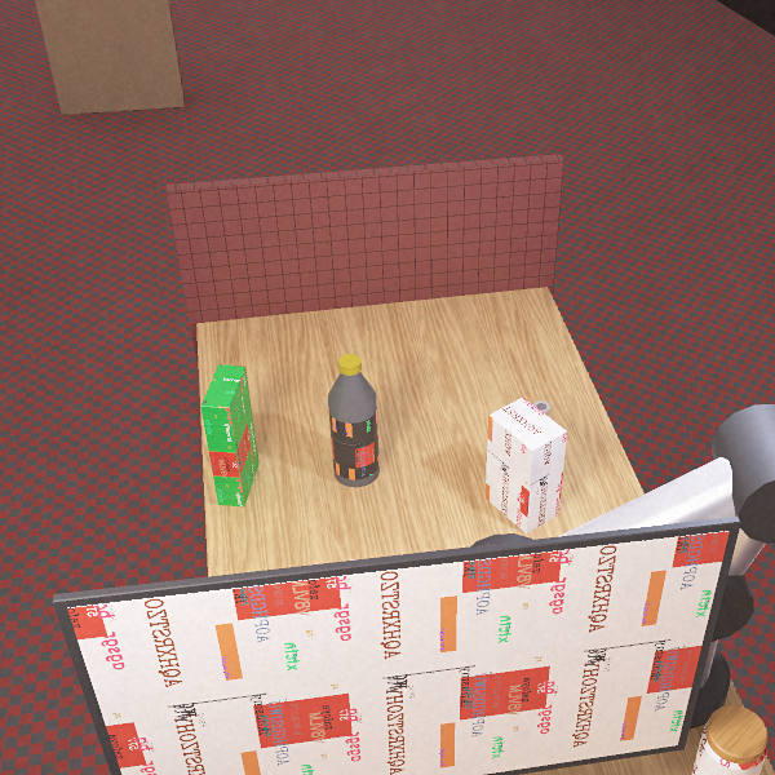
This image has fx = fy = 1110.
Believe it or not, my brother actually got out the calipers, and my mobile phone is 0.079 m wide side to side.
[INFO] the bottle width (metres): 0.063
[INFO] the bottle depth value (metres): 1.5
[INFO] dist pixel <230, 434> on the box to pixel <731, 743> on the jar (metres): 0.734
